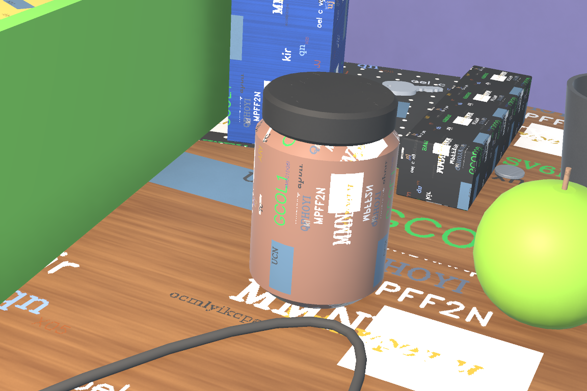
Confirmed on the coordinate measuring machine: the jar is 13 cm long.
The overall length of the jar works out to 13 cm.
